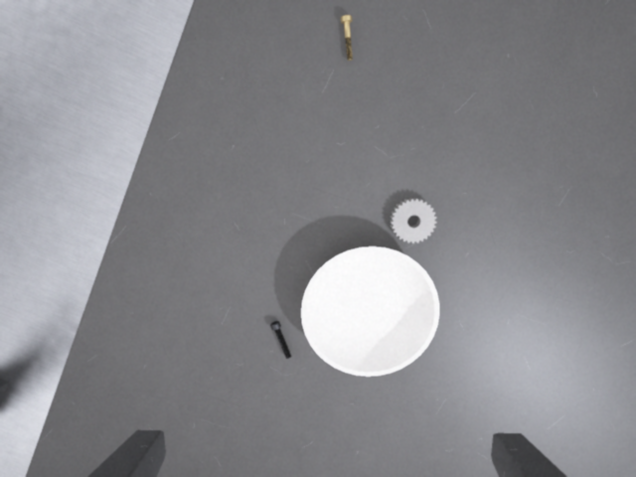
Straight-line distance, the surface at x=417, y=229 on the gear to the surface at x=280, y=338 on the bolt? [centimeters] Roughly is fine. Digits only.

13

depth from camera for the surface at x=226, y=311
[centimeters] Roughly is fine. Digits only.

32

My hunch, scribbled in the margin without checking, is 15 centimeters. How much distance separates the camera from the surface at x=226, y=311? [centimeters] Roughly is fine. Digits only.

32

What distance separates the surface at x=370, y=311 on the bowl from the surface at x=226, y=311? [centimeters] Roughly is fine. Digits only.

11

